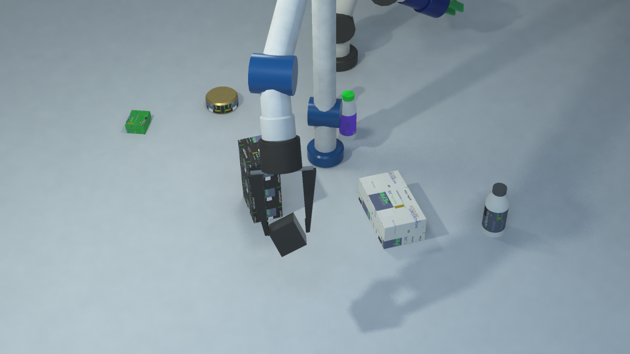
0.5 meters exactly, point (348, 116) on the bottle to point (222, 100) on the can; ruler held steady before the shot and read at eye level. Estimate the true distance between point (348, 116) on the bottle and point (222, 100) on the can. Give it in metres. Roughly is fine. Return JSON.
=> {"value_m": 0.5}
